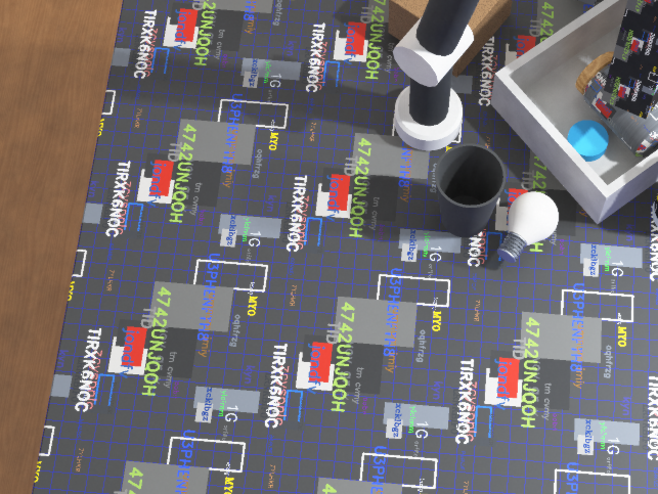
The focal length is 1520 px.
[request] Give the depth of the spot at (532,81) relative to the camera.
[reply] 6 feet
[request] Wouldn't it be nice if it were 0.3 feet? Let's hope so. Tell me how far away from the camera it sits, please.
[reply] 6 feet
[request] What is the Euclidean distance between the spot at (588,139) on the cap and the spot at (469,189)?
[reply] 0.5 feet
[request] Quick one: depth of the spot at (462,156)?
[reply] 5.6 feet
